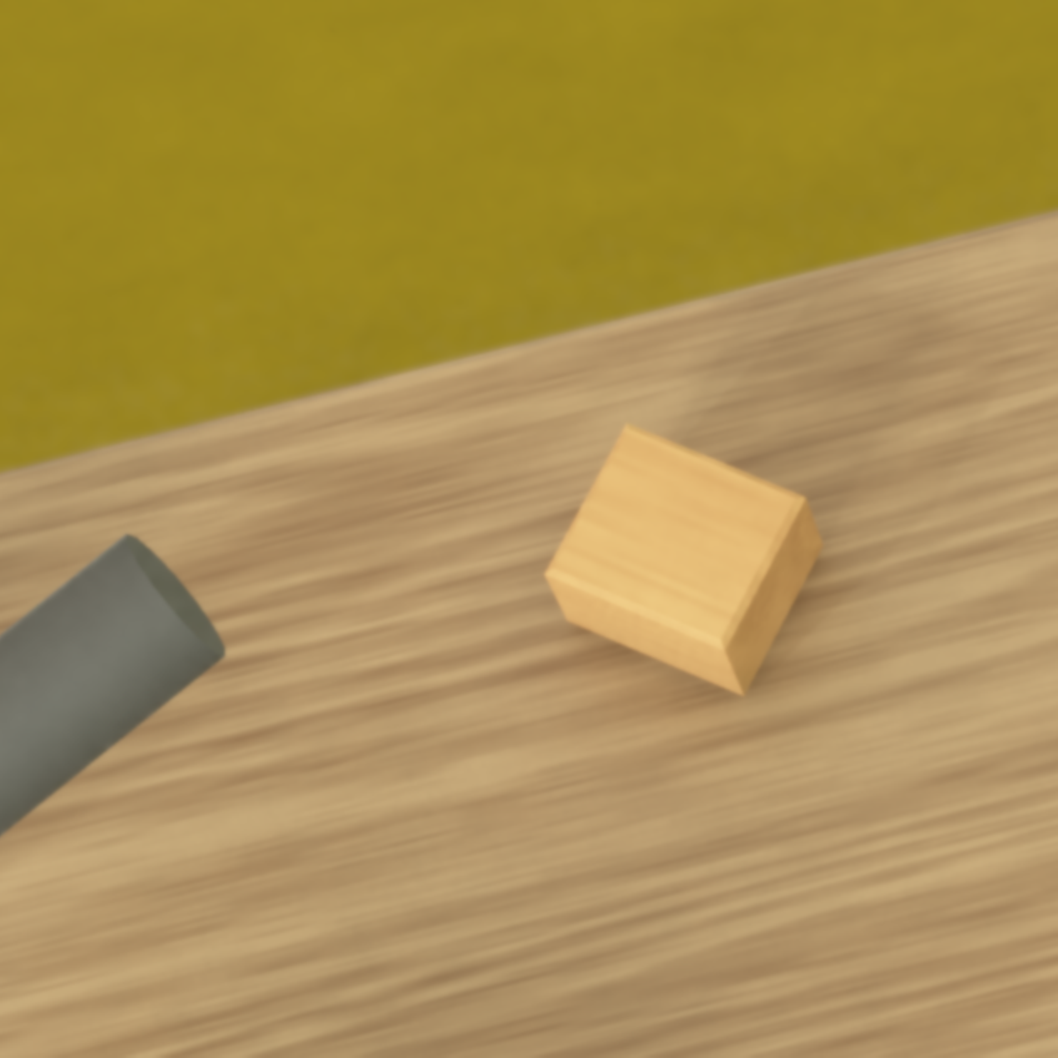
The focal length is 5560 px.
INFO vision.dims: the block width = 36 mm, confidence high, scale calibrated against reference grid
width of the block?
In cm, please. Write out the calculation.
Actual size = 3.6 cm (given)
There's nothing to calculate: the width is 3.6 cm.
